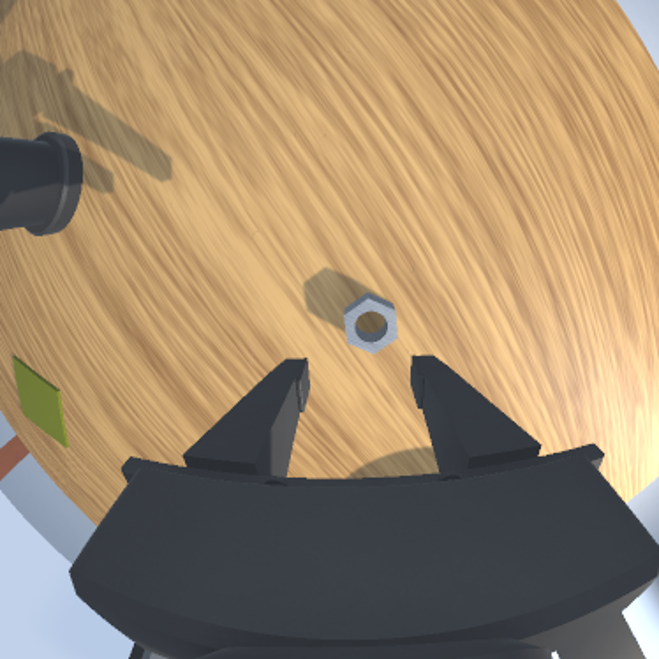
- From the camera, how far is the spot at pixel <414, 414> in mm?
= 244
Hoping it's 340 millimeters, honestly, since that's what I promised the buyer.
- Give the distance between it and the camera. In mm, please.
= 244
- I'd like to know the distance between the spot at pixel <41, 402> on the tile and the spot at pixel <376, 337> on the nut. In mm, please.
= 391
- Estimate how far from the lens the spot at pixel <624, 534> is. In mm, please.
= 30
